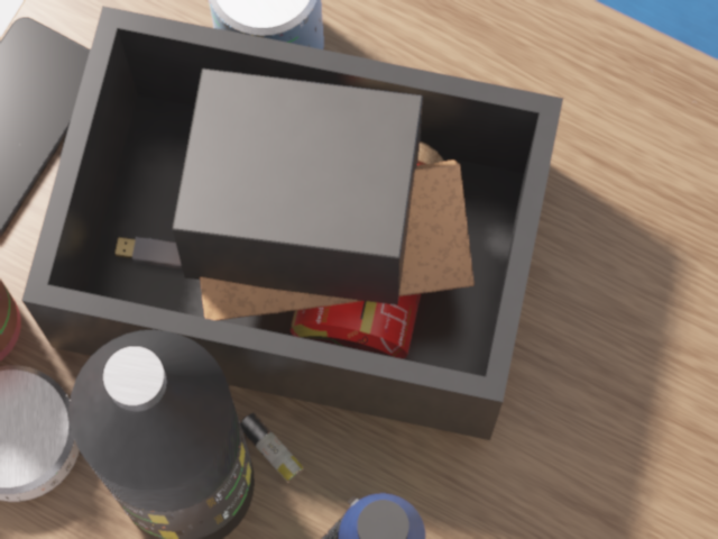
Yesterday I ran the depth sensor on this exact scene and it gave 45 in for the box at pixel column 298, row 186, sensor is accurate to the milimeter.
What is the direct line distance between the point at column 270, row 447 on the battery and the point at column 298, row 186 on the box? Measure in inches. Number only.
8
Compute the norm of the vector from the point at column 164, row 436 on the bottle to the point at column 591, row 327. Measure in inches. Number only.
15
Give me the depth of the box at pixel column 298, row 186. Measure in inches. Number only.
45
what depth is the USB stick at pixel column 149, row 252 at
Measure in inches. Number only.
51
